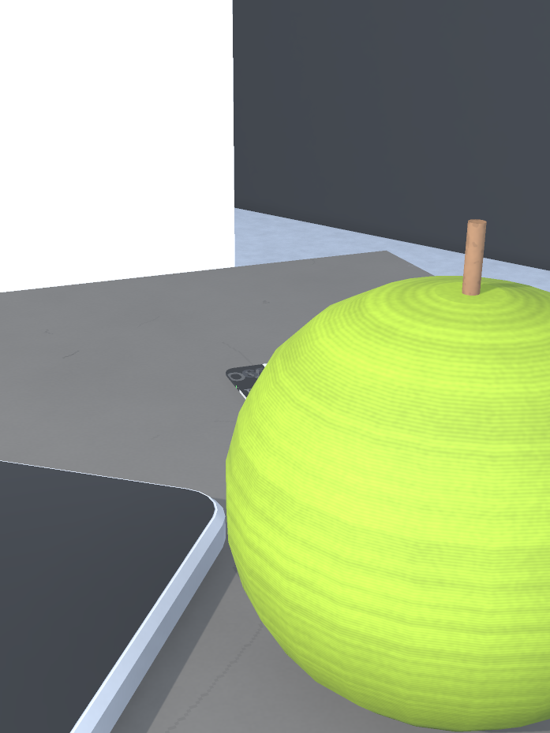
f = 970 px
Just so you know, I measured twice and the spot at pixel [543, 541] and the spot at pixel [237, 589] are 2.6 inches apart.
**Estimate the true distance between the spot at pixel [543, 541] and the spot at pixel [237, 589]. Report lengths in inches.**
2.6 inches

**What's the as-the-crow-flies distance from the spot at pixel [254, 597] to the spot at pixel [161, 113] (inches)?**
15.1 inches

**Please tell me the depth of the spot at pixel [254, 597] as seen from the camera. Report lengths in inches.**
4.6 inches

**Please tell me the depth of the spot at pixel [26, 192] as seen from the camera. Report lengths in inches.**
17.9 inches

